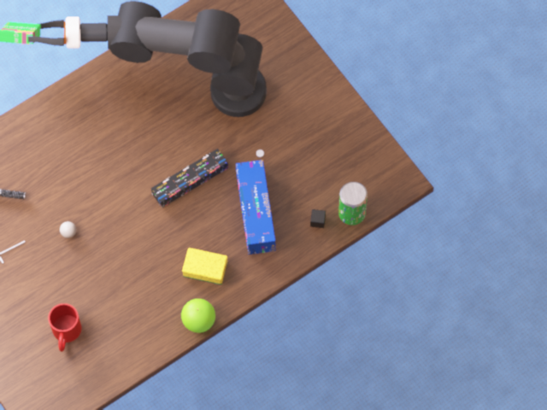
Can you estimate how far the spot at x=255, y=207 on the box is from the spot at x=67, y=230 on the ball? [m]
Roughly 0.46 m.
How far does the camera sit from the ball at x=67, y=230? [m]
I'd say 4.51 m.
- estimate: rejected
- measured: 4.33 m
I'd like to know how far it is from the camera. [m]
That's 4.33 m.
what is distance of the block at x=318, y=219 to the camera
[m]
4.34 m from the camera.
